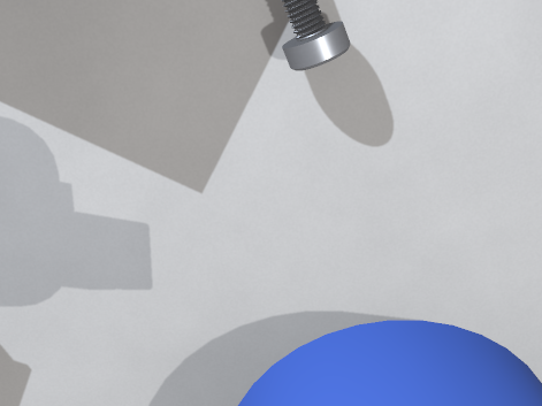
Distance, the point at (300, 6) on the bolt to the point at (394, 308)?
Around 9.2 cm
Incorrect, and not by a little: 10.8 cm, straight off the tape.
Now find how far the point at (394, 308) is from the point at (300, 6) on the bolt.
10.8 cm
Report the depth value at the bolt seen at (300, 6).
Around 17.2 cm
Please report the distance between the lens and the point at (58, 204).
Around 20.7 cm
